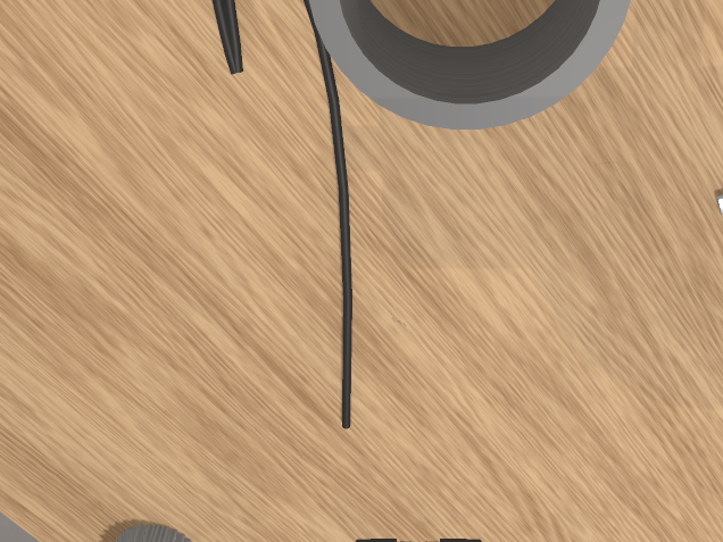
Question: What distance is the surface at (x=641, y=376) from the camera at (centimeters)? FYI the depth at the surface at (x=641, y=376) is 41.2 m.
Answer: It looks closer to 41.2 cm, so I'd double-check that 41.2 m.

